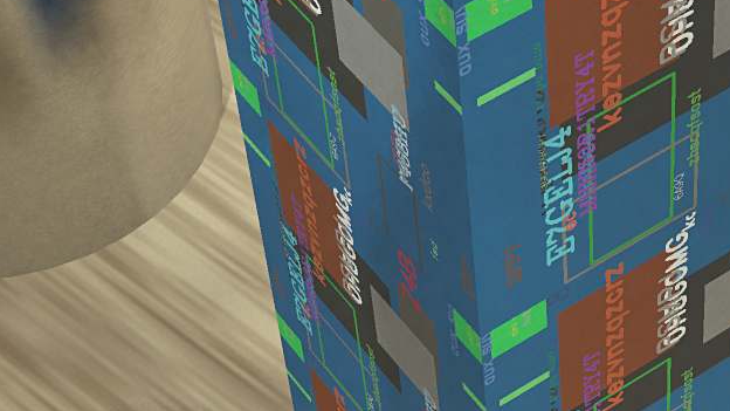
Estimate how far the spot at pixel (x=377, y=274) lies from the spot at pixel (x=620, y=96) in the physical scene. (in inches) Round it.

In the real scene, the spot at pixel (x=620, y=96) and the spot at pixel (x=377, y=274) are separated by 2 inches, point to point.

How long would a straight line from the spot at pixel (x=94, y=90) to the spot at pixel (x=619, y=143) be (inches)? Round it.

The straight-line distance between the spot at pixel (x=94, y=90) and the spot at pixel (x=619, y=143) is 6 inches.

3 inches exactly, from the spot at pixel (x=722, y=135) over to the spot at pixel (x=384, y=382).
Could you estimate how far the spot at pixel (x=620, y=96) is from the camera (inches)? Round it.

The camera sees the spot at pixel (x=620, y=96) at a depth of 12 inches.

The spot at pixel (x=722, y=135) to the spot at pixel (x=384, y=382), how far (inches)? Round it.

Measured point to point, the spot at pixel (x=722, y=135) and the spot at pixel (x=384, y=382) are 3 inches apart.

